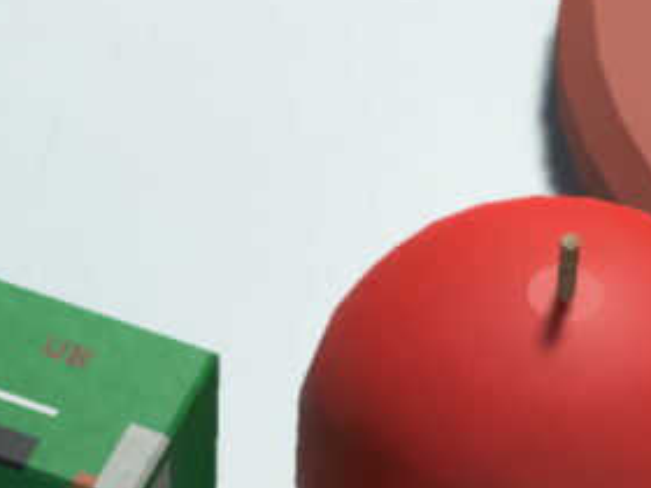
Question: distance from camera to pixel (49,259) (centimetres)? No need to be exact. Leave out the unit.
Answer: 79

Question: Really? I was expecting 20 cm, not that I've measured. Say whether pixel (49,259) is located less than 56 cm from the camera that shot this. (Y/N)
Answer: N

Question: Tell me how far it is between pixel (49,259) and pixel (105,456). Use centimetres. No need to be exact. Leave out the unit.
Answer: 12

